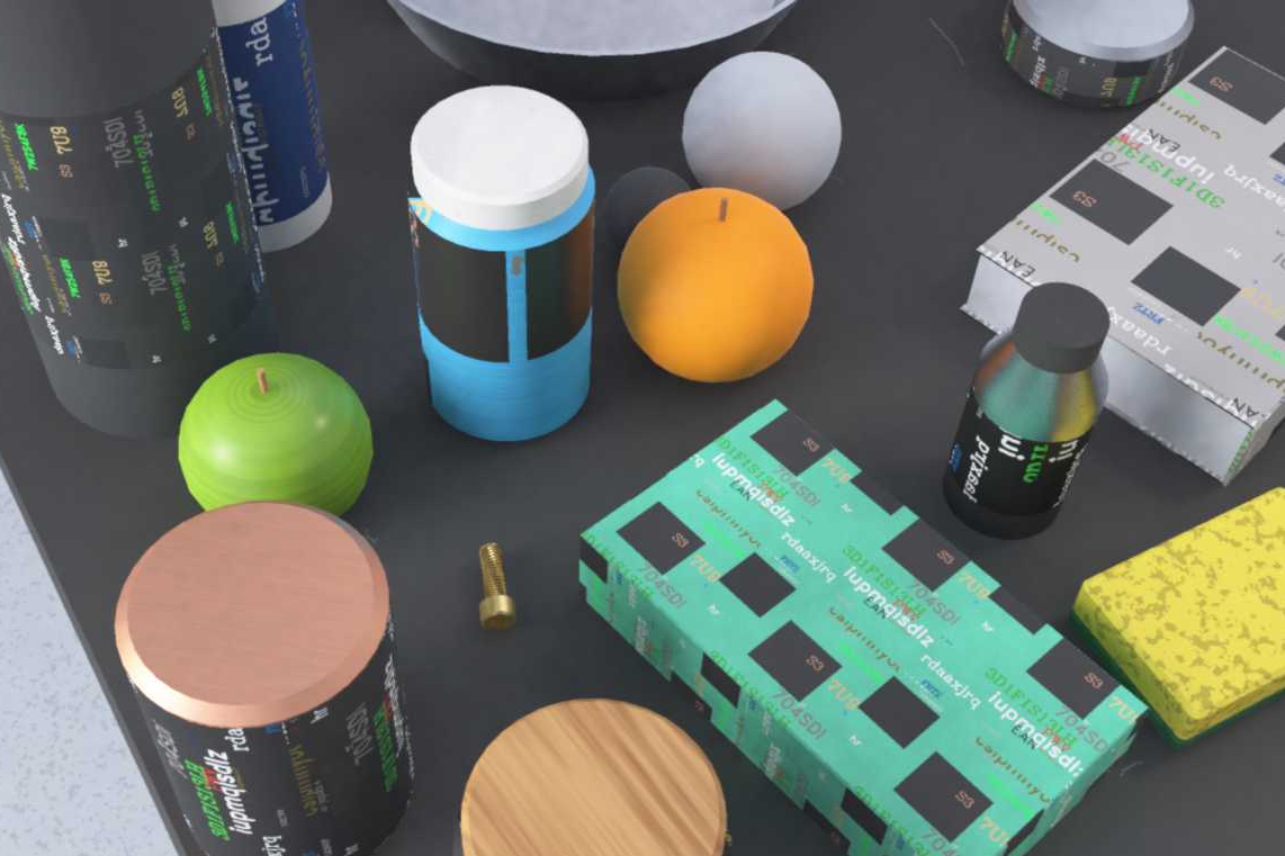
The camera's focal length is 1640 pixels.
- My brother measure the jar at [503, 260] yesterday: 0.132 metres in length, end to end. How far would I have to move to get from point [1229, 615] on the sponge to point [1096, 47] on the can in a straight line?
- I get 0.296 metres.
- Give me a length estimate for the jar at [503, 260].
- 0.132 metres, as you mentioned.
